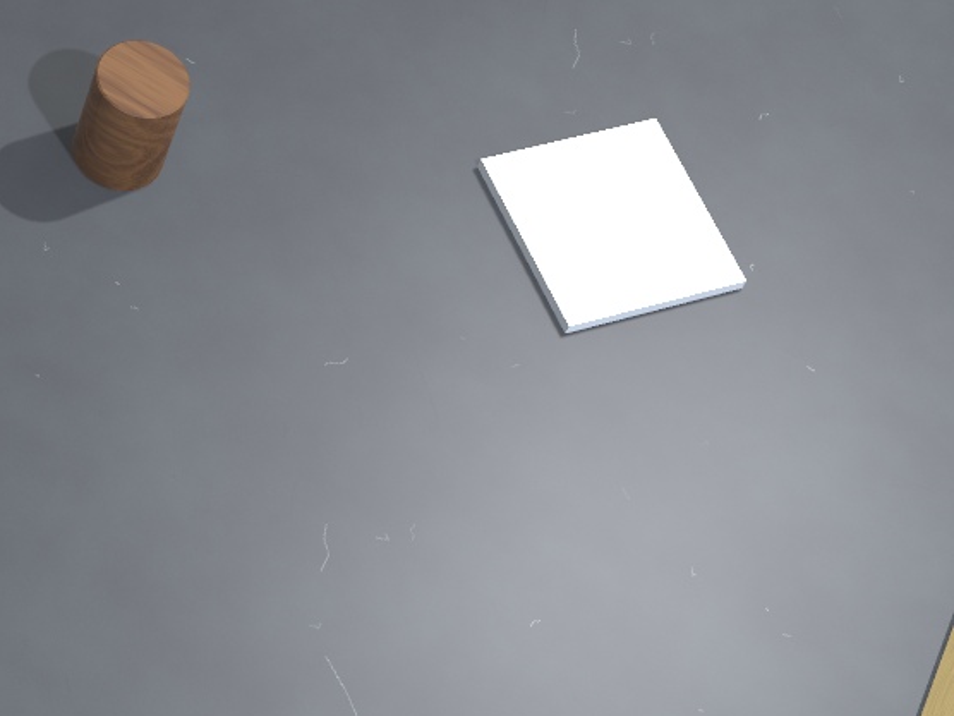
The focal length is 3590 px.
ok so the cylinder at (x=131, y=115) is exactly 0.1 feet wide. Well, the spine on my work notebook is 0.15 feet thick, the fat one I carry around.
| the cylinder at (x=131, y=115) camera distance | 3.8 feet |
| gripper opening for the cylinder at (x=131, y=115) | 0.1 feet |
